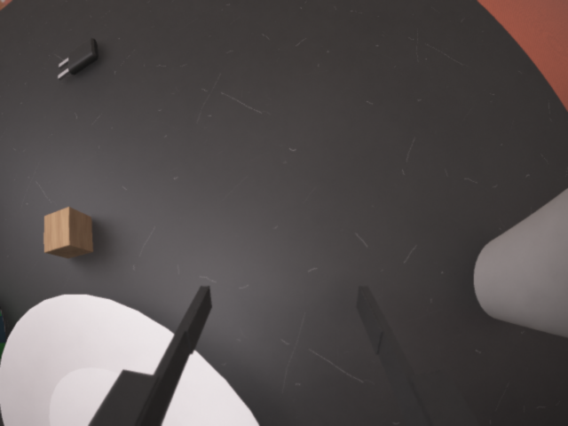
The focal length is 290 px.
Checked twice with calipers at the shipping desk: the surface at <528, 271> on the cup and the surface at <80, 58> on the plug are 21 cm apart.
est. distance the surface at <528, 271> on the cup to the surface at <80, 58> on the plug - 21 cm
